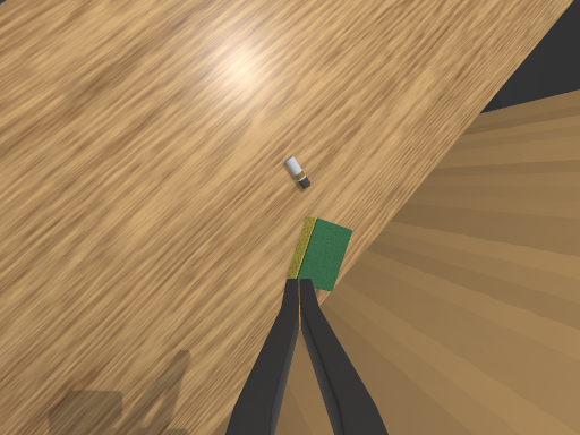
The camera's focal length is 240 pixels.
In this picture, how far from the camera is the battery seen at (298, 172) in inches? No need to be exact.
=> 14in
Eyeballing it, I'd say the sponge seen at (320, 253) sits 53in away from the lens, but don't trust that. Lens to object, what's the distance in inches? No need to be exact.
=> 14in
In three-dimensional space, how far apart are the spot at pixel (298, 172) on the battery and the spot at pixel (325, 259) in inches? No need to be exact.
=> 5in
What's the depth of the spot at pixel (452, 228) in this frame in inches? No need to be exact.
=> 29in
